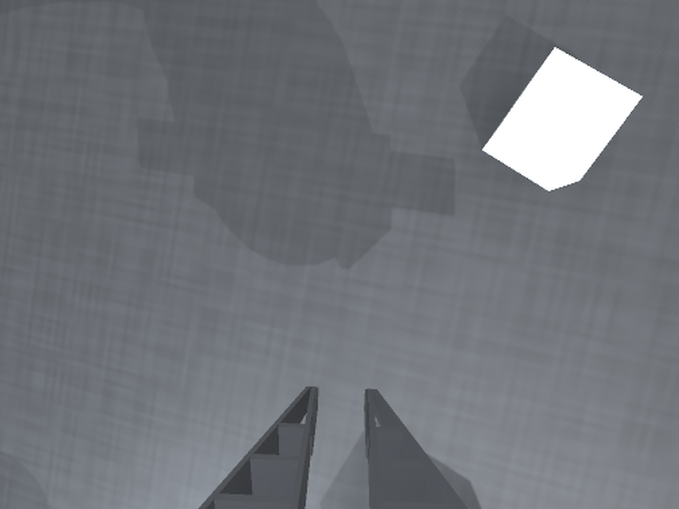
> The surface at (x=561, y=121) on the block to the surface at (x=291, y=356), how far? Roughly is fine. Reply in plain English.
Around 15 centimetres, point to point.
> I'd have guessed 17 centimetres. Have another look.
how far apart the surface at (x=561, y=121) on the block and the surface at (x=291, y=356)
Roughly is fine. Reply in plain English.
I'd say 15 centimetres.
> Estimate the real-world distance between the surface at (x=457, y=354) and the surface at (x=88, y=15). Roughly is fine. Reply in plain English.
My estimate is 25 centimetres.
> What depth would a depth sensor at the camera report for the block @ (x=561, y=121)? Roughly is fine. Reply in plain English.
It's 14 centimetres away.
